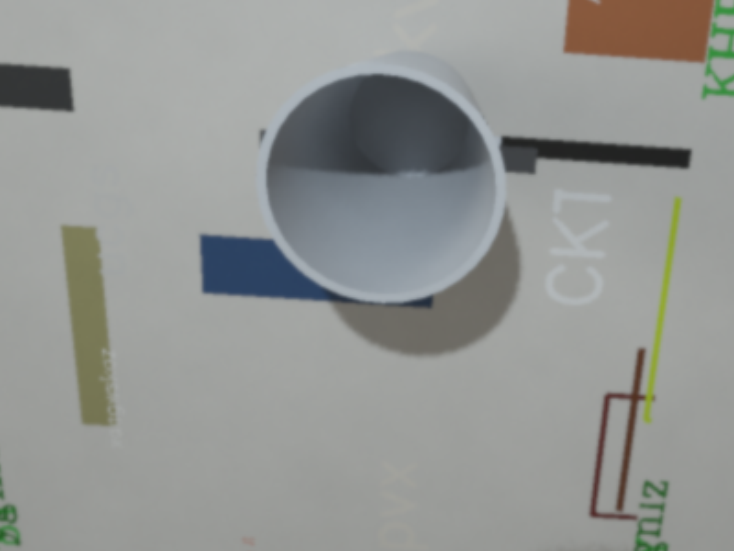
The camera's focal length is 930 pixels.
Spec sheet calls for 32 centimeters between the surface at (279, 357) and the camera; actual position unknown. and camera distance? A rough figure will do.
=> 43 centimeters
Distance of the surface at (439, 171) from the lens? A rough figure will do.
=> 38 centimeters
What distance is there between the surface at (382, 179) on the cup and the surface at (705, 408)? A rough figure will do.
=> 18 centimeters
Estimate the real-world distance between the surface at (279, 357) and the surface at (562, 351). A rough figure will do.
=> 13 centimeters
